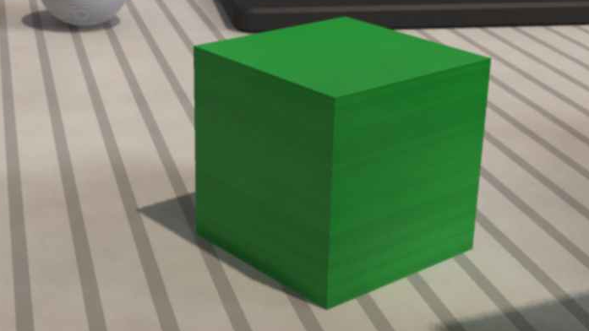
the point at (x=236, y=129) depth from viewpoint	0.26 meters
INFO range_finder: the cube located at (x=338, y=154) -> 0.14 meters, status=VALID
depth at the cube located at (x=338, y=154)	0.14 meters
